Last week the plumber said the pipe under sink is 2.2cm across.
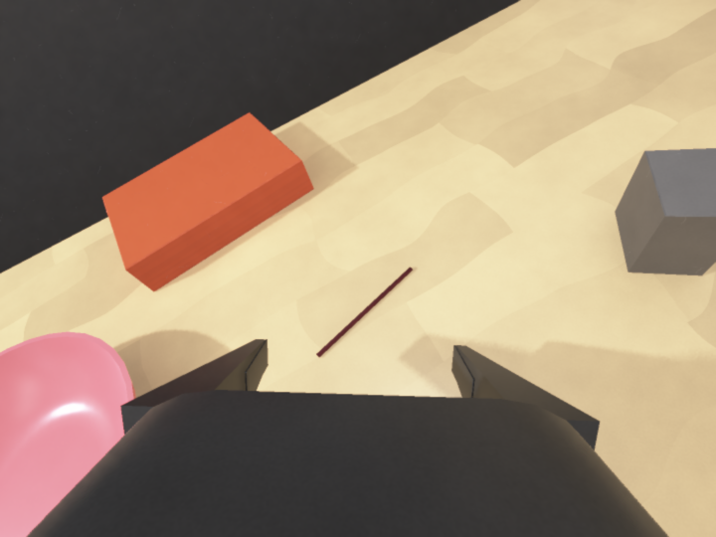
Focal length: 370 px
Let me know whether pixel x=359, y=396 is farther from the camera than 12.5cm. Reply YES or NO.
NO
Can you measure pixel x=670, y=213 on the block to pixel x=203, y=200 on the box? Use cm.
27.4cm
